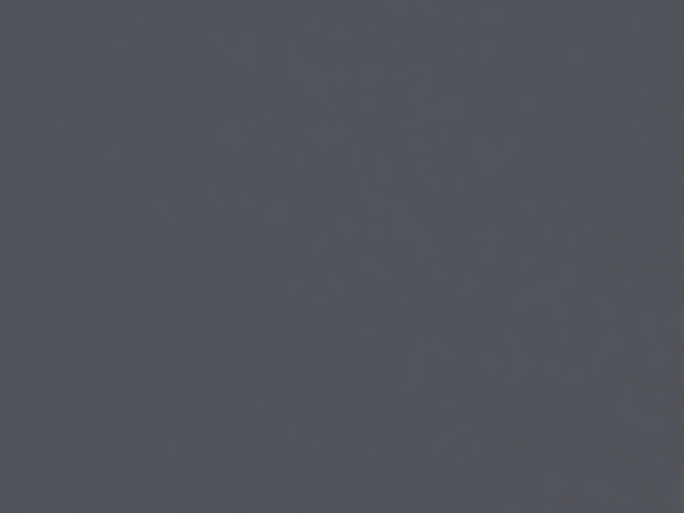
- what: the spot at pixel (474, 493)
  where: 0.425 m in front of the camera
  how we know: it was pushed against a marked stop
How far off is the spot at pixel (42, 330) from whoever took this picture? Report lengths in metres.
0.429 m
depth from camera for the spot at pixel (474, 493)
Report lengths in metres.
0.425 m
